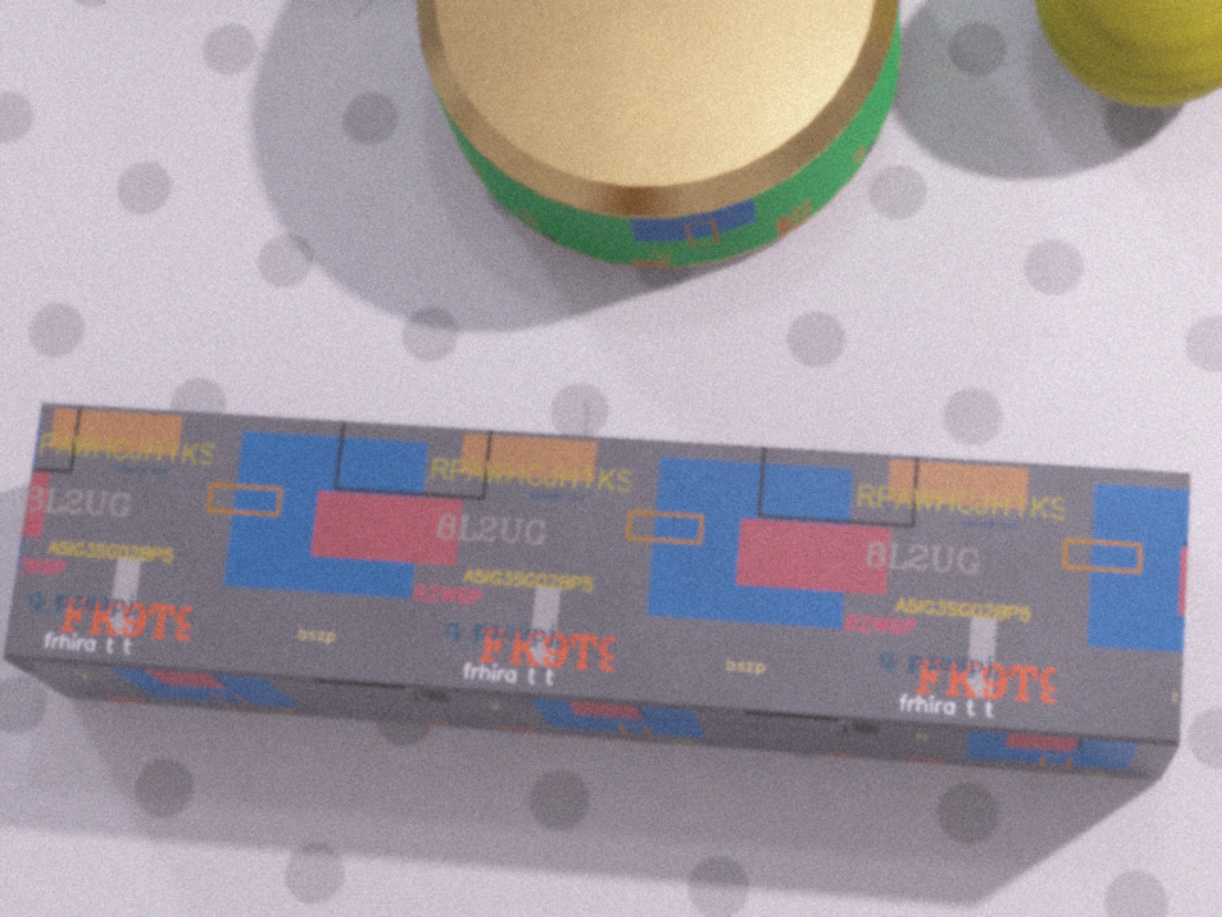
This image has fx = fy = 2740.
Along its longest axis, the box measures 19 cm.
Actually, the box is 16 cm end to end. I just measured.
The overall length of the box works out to 16 cm.
